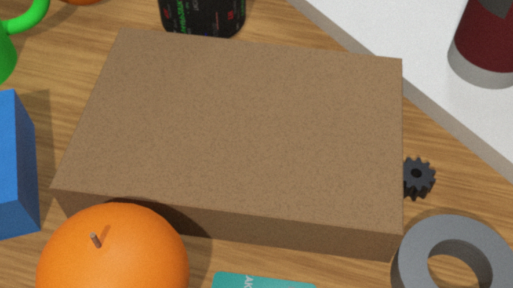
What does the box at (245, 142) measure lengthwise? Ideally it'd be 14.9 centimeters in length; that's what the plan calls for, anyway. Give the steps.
Depth ≈ 28.2 cm
Endpoints: (80, 117), (402, 161)
Size in the image = √((402 − 80)² + (161 − 117)²) = 325 px
Focal length ≈ 520 px
Physical size = depth × size in the image ÷ focal length = 28.2 × 325 ÷ 520 = 17.6 cm
